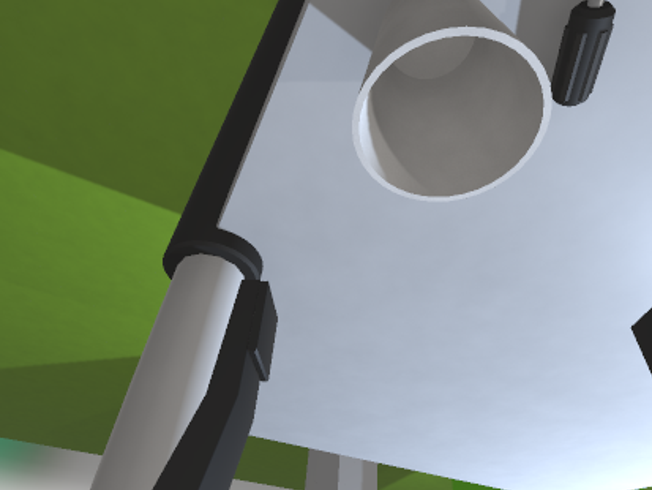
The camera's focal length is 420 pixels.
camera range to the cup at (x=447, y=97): 240 mm
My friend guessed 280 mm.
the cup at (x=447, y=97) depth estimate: 240 mm
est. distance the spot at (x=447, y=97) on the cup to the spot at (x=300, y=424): 643 mm
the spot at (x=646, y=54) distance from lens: 236 mm
